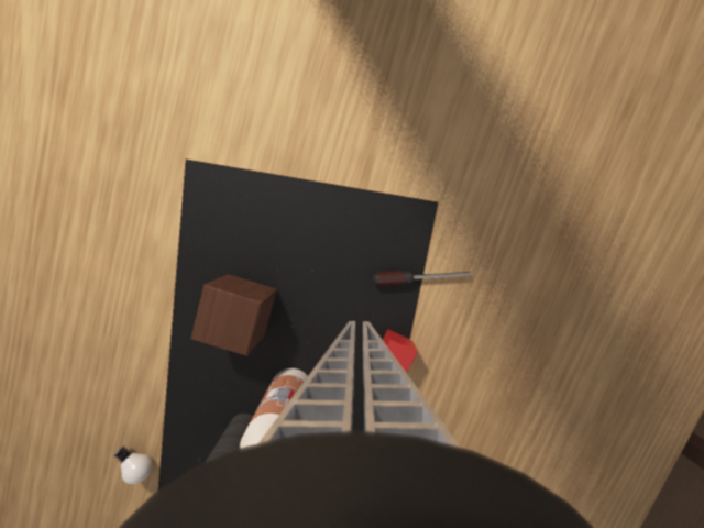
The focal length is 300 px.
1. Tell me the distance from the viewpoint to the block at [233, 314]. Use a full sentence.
Measured from the camera, the block at [233, 314] is 28cm away.
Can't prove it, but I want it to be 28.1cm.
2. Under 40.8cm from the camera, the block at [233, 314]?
Yes
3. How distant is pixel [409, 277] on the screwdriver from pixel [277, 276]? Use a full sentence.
Between pixel [409, 277] on the screwdriver and pixel [277, 276], the distance is 14.2cm.
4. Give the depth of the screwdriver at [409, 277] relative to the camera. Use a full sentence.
The screwdriver at [409, 277] sits 31.5cm from the camera.
